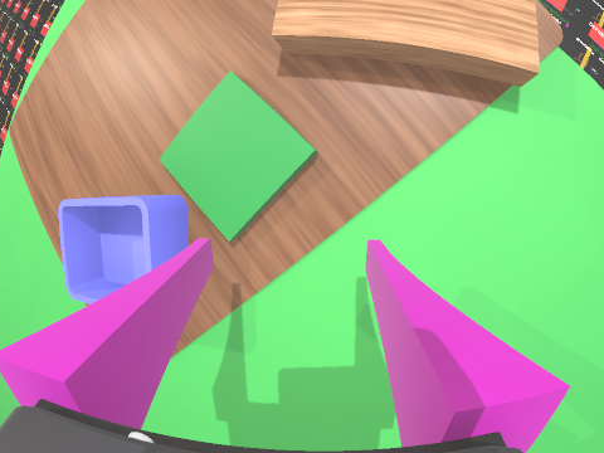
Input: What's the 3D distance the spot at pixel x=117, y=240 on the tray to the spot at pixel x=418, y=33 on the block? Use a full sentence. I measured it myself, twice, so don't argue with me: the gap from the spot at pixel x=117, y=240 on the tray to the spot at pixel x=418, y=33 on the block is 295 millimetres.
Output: The distance from the spot at pixel x=117, y=240 on the tray to the spot at pixel x=418, y=33 on the block is 295 millimetres.
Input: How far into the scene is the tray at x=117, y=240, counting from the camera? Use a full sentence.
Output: The tray at x=117, y=240 has a depth from the camera of 274 millimetres.
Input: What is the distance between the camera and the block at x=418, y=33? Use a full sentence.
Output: Along the camera's viewing axis, the block at x=418, y=33 is 169 millimetres out.
